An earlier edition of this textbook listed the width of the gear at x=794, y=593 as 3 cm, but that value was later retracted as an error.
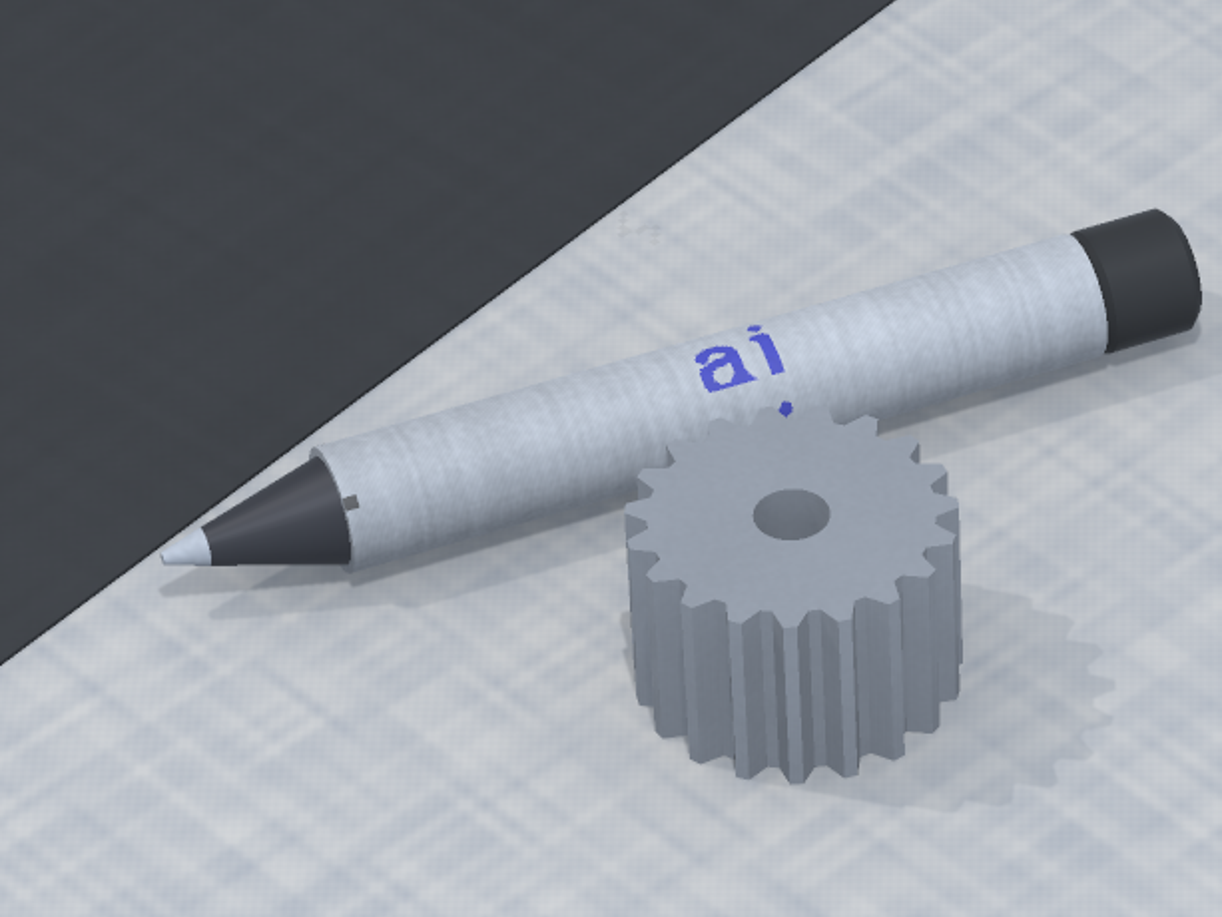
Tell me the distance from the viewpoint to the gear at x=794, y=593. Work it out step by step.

Physical span ≈ 3.0 cm
Endpoints: (630, 602), (959, 586)
Apparent span = √((959 − 630)² + (602 − 586)²) = 329 px
Focal length ≈ 8150 px
Depth = focal length × physical span / apparent span = 8150 × 3.0 / 329 = 74.3 cm
